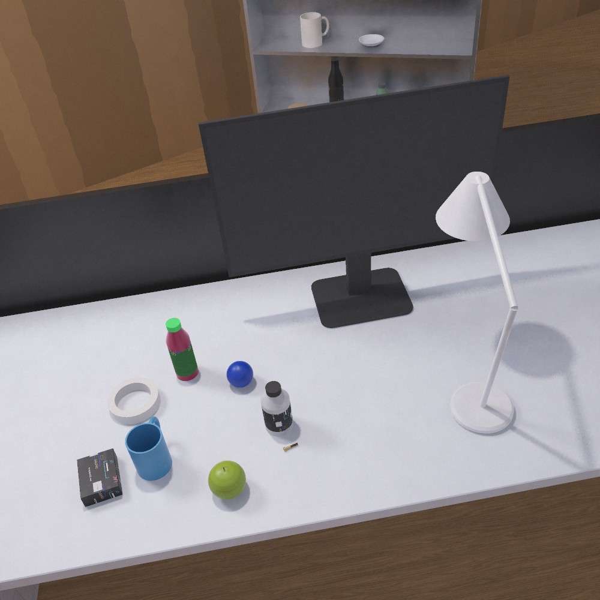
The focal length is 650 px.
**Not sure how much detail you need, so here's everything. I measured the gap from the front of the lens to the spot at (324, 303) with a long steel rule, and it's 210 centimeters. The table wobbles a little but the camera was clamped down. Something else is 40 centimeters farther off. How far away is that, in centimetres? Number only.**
250

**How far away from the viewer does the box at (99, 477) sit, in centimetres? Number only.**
164.5

